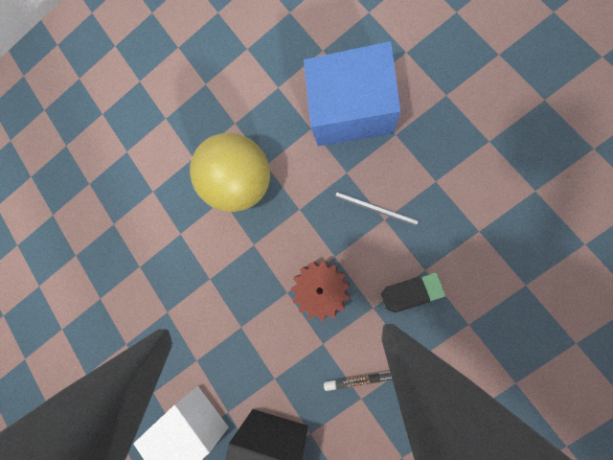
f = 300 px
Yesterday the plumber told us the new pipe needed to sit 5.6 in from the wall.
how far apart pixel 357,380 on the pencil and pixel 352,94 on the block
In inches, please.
Roughly 9.3 in
